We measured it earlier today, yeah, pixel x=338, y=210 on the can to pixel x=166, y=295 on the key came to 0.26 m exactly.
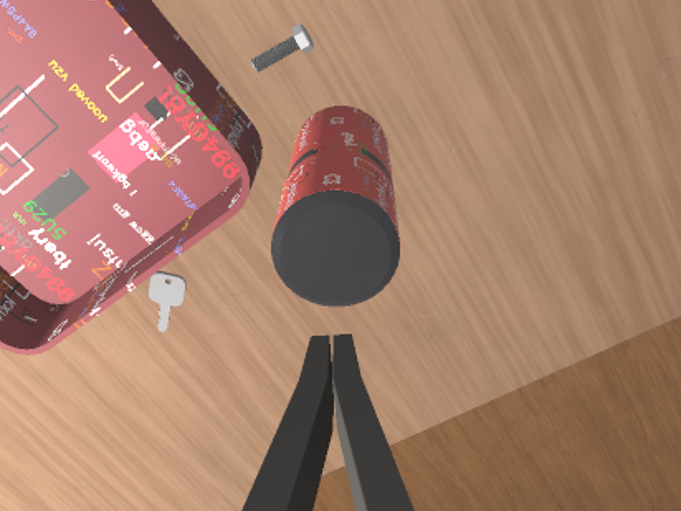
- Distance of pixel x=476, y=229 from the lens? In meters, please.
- 0.53 m.
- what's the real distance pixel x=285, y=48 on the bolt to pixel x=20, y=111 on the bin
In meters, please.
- 0.19 m.
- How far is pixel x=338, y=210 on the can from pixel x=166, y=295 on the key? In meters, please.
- 0.26 m.
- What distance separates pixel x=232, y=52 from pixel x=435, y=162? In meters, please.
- 0.16 m.
